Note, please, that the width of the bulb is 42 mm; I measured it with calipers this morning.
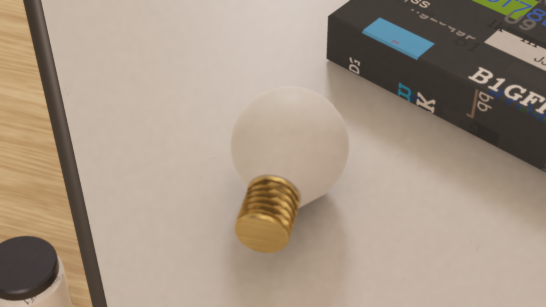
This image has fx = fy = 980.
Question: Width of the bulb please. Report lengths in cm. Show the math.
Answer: Actual size ≈ 4.2 cm (given)
No estimate is needed, so the answer is 4.2 cm.
